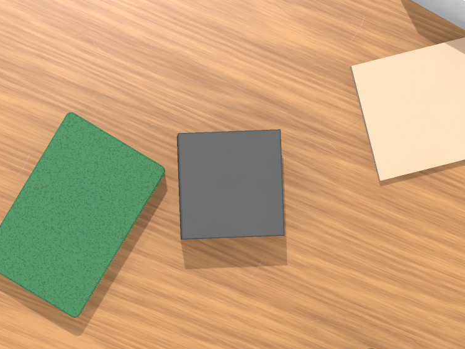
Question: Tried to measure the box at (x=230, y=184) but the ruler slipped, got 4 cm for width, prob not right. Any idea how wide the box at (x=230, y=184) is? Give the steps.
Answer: Distance ≈ 93.4 cm
Opposite edges: (179, 186), (282, 182)
Span in the image = √((282 - 179)² + (186 - 182)²) = 103 px
Focal length ≈ 1540 px
Actual span = distance × span in the image / focal length = 93.4 × 103 / 1540 = 6.2 cm
